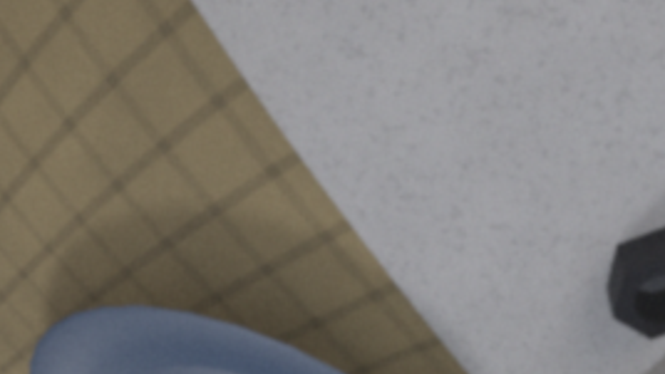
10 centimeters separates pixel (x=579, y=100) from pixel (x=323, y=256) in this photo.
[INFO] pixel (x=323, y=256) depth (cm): 21
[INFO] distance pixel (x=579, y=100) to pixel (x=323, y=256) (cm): 10
